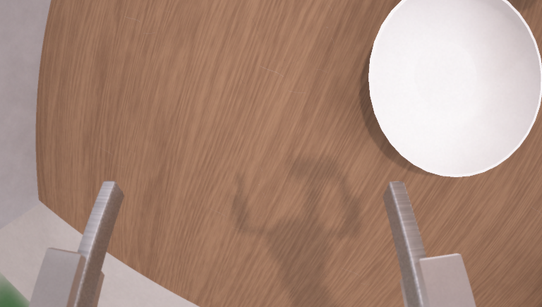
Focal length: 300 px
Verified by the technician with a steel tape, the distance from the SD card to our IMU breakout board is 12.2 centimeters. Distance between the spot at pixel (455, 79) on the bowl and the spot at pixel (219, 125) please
around 28.3 centimeters
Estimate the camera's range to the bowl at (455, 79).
around 27.6 centimeters
